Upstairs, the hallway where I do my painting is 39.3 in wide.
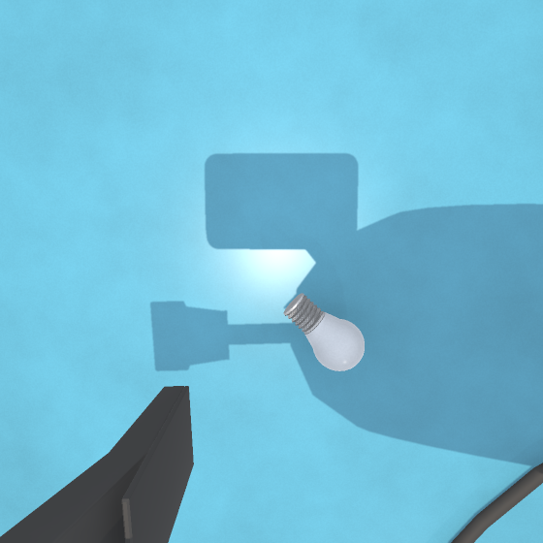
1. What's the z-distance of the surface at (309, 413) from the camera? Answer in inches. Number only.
7.2
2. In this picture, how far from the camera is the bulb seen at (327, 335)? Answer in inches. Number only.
6.1
